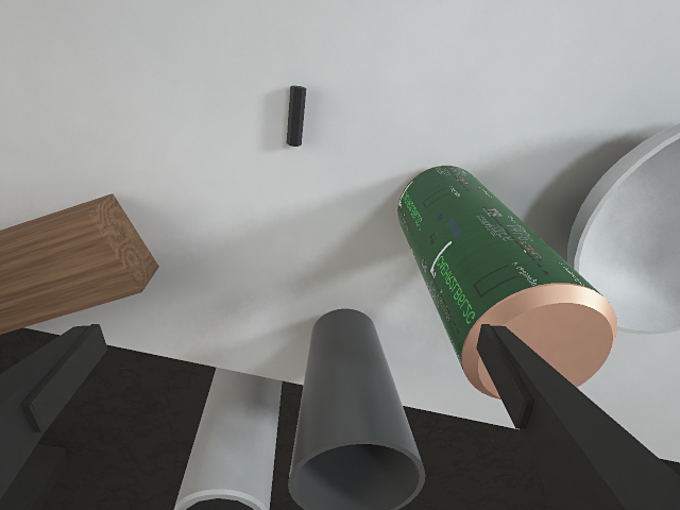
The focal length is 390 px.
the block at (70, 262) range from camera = 22 cm
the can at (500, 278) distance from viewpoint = 13 cm
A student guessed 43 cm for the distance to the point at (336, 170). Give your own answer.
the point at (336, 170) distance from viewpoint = 23 cm
